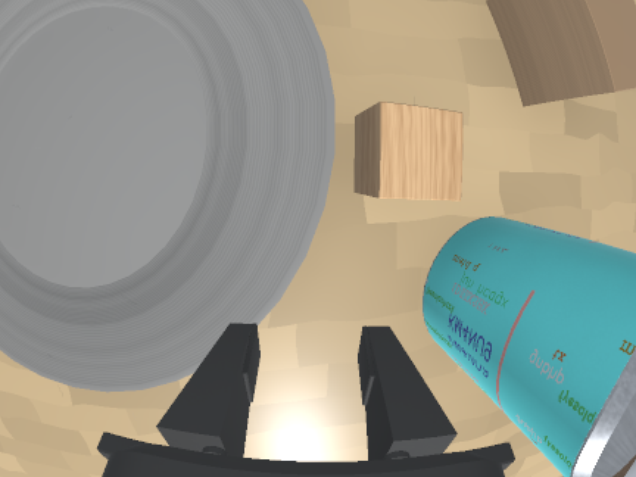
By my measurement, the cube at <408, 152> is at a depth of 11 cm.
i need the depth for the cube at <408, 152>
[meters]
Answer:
0.11 metres
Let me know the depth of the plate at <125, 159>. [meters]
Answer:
About 0.121 metres
